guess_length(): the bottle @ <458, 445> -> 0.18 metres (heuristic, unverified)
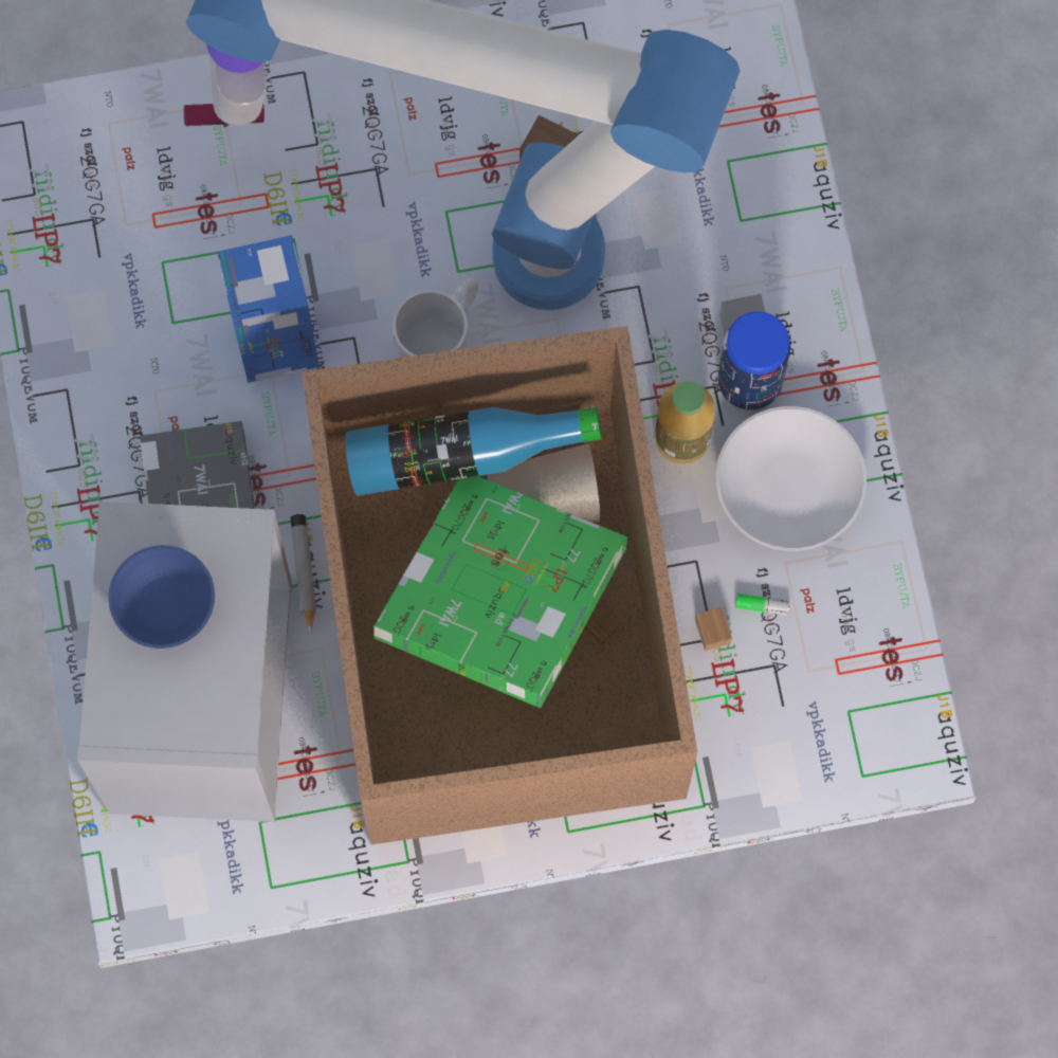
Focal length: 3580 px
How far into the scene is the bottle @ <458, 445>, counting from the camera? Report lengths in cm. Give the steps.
Physical span: about 23.2 cm
Edge pixels: (348, 464), (599, 423)
Apparent span = sqrt((599 - 348)^2 + (464 - 423)^2) = 254 px
Depth = focal length * physical span / apparent span = 3580 * 23.2 / 254 = 327.0 cm
